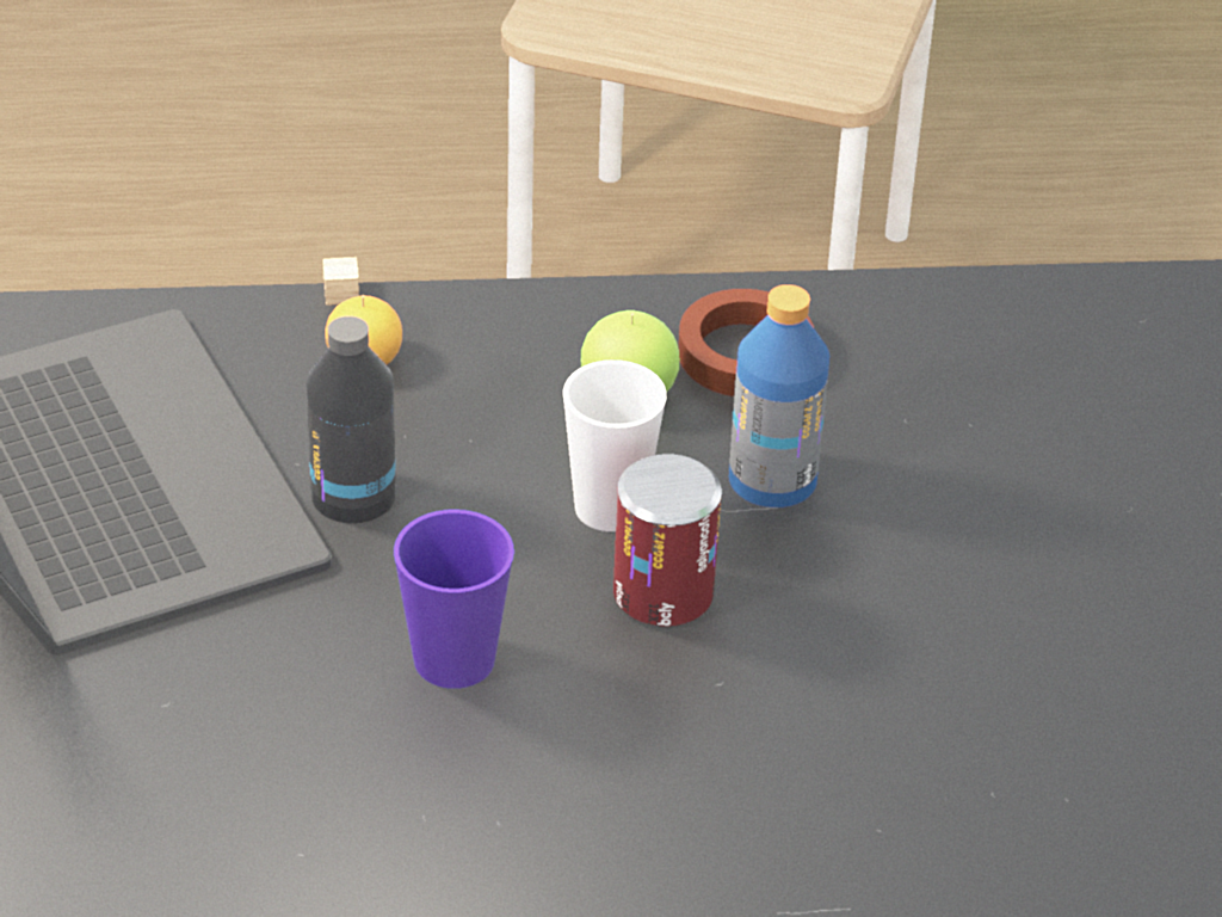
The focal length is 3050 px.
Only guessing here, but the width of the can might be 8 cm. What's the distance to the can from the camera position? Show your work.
Physical size ≈ 7.2 cm
Edges: (616, 538), (716, 542)
Apparent size = sqrt((716 - 616)^2 + (542 - 538)^2) = 100 px
Distance from the camera = focal length * physical size / apparent size = 3050 * 7.2 / 100 = 219.6 cm
